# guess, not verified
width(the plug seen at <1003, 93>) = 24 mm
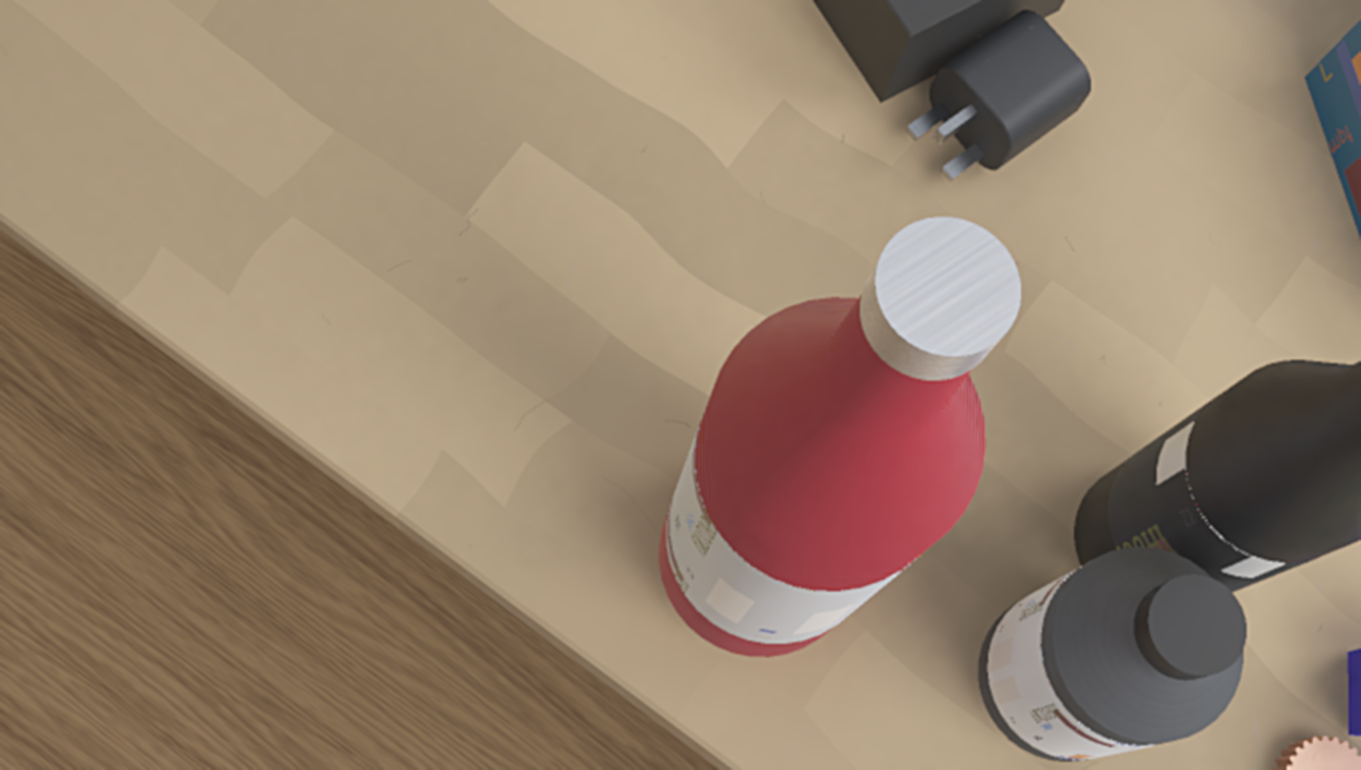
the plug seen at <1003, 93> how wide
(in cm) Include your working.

Distance from the camera ≈ 65.0 cm
Opposite edges: (962, 53), (1030, 145)
Size in the image = √((1030 − 962)² + (145 − 53)²) = 114 px
Focal length ≈ 1660 px
Physical size = distance from the camera × size in the image ÷ focal length = 65.0 × 114 ÷ 1660 = 4.5 cm
